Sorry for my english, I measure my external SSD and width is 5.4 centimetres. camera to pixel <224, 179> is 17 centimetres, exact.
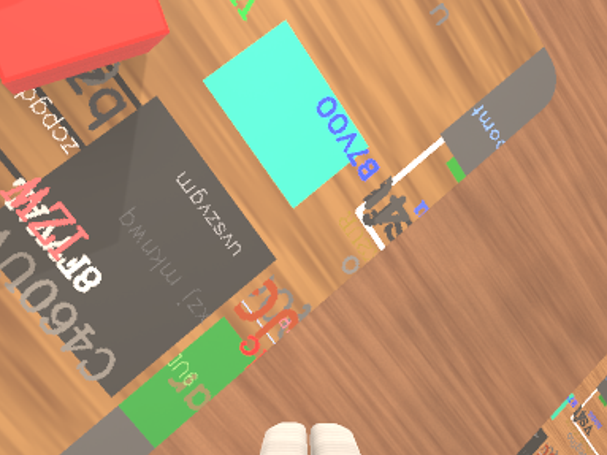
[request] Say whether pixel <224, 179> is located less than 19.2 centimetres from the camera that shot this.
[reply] yep
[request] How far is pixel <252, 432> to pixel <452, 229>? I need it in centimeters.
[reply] 8.4
